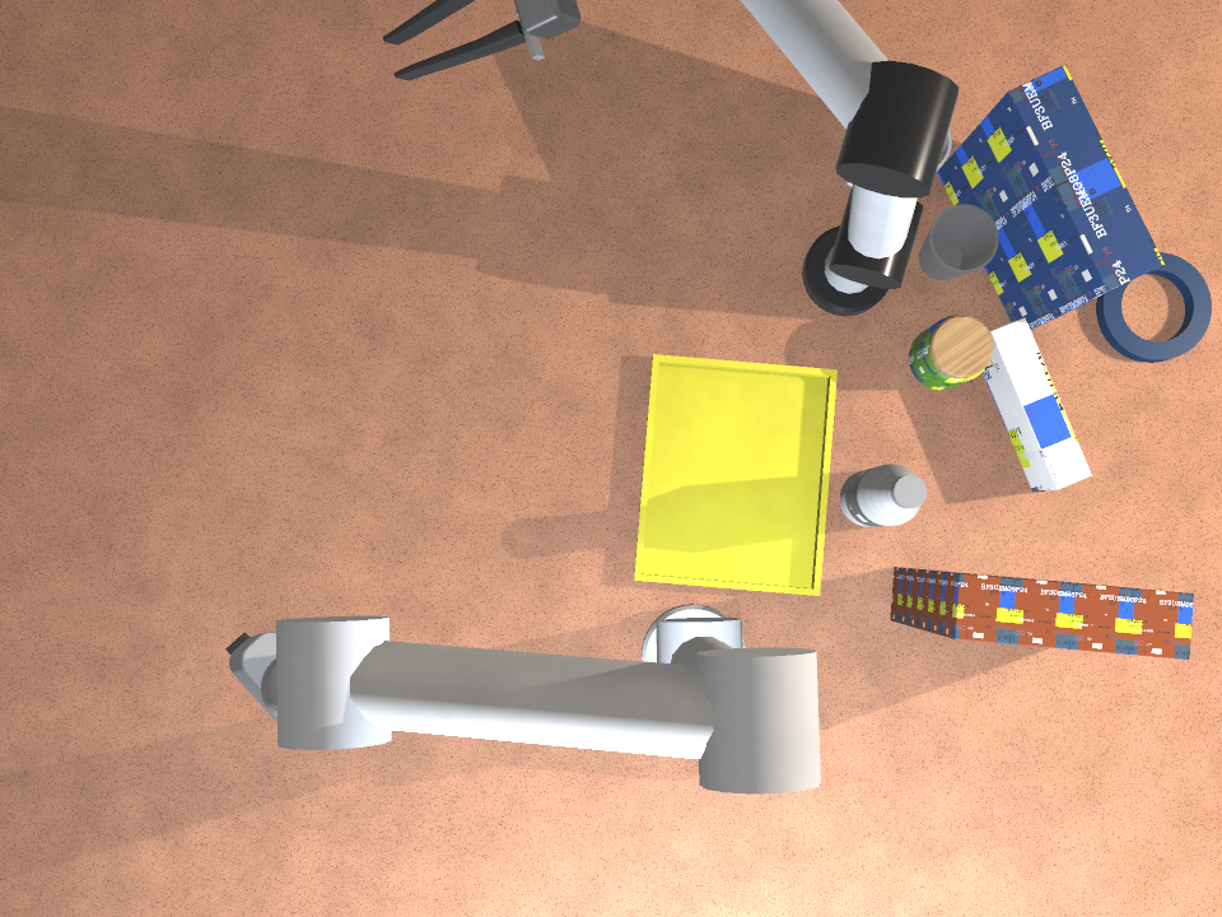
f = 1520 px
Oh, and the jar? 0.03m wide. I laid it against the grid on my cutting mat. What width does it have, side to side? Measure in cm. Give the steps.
Real size ≈ 3.0 cm (from the question)
So the width is 3.0 cm.
